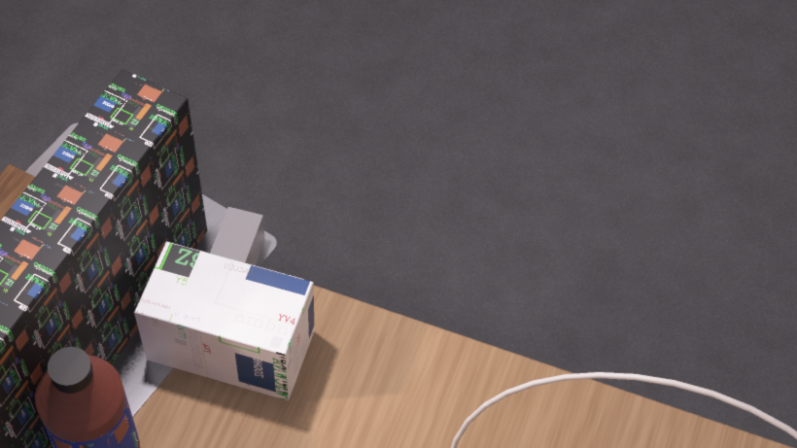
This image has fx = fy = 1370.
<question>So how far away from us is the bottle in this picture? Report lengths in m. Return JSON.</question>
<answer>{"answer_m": 0.968}</answer>
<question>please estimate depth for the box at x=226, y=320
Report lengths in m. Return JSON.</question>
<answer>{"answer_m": 1.041}</answer>
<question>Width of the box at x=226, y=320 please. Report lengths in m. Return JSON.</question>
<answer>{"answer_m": 0.139}</answer>
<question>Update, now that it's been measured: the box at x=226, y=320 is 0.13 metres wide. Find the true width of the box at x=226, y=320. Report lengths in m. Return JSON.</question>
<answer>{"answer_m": 0.13}</answer>
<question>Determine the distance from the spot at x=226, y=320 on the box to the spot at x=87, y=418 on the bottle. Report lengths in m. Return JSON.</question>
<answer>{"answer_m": 0.127}</answer>
